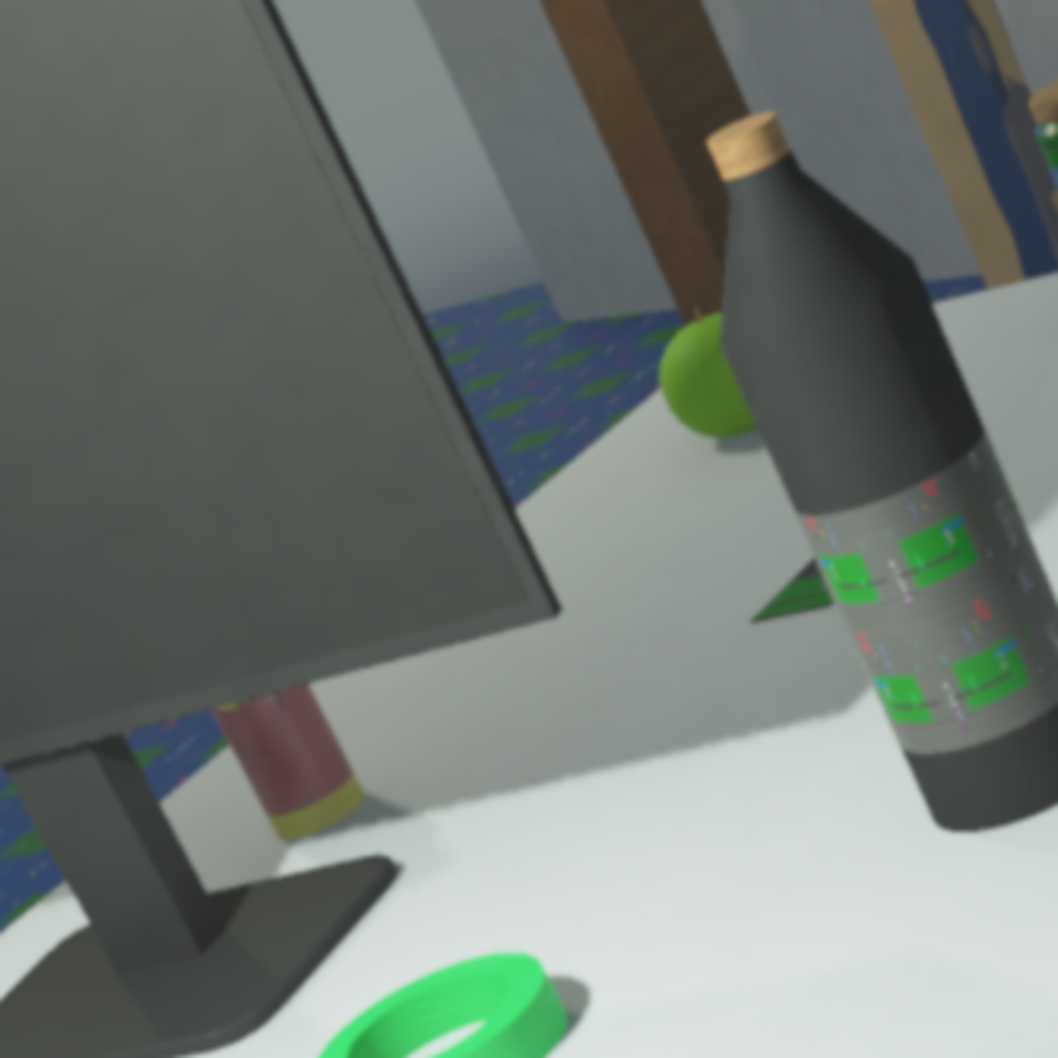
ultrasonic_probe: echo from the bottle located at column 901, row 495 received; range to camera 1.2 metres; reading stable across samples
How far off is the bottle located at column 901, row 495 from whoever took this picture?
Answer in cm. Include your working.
Depth ≈ 120.0 cm (from the question)
There's nothing to calculate: the depth is 120.0 cm.
